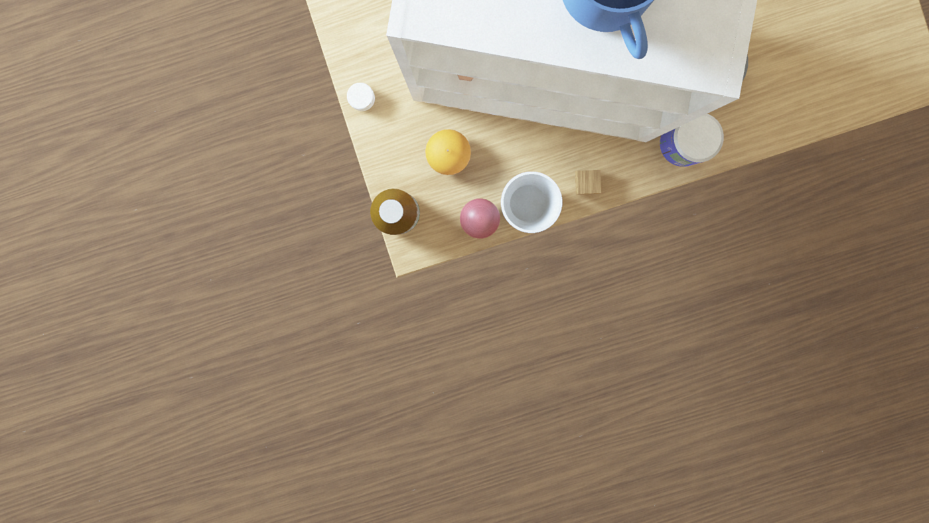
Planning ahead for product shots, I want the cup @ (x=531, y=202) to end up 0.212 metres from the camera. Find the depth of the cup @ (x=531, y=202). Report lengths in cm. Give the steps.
True size ≈ 8.6 cm
Edges: (501, 202), (561, 202)
Size in pixels = 561 - 501 = 60 px
Focal length ≈ 1190 px
Distance from the camera = focal length * true size / size in pixels = 1190 * 8.6 / 60 = 170.6 cm
